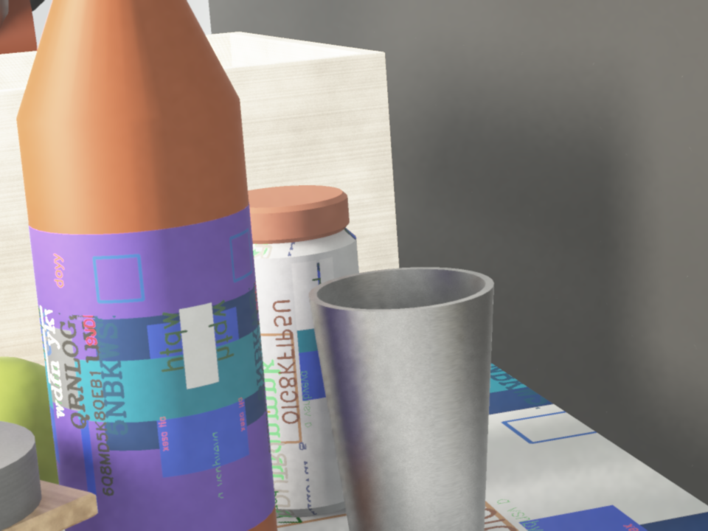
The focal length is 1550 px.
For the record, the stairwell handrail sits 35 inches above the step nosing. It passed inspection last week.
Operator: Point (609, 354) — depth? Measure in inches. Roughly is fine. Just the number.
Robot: 42
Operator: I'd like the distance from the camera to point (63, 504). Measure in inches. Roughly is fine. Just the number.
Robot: 19
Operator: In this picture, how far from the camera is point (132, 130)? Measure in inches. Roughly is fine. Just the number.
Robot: 19
